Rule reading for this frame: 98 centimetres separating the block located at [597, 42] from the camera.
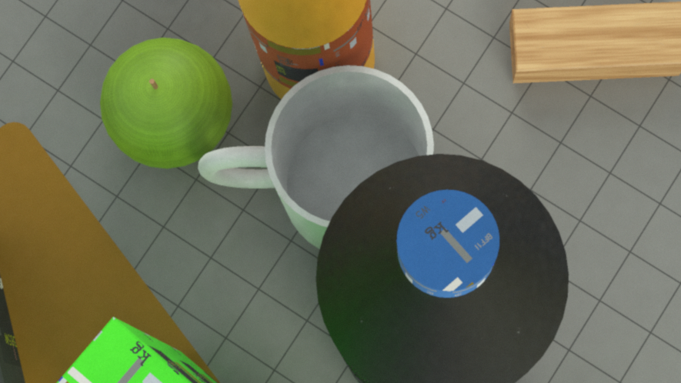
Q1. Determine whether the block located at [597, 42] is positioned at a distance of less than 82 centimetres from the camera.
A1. nope

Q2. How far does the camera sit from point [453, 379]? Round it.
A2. 63 centimetres

